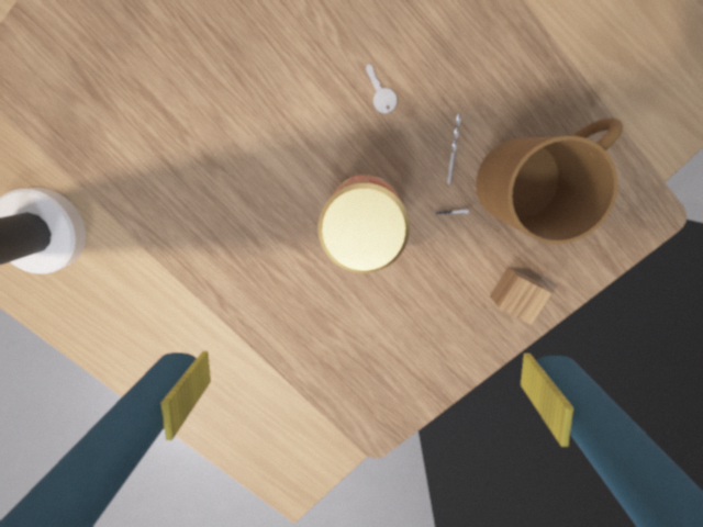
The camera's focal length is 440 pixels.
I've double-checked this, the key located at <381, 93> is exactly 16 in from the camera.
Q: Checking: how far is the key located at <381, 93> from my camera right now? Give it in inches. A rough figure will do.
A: 16 in
